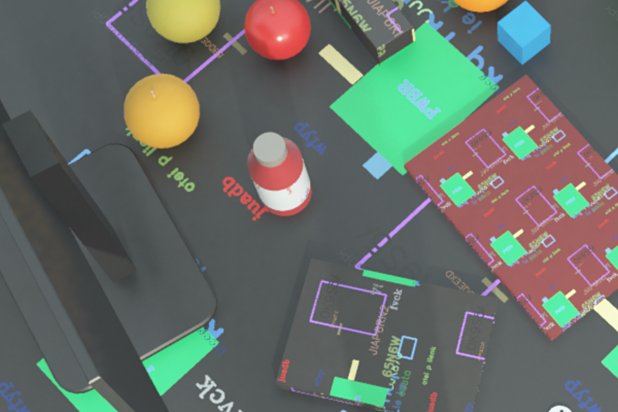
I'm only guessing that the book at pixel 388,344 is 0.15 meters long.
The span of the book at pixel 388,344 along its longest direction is 0.19 meters.
